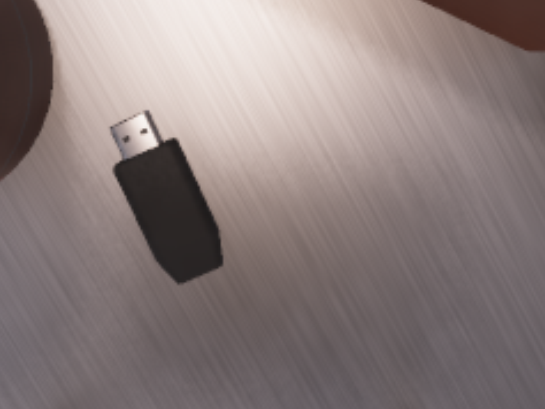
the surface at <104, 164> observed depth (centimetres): 15.2
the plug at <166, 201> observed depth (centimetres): 14.7
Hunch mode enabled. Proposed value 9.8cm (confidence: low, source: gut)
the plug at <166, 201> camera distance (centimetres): 14.7
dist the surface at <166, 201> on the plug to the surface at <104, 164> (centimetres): 1.6
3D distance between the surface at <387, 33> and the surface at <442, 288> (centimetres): 5.1
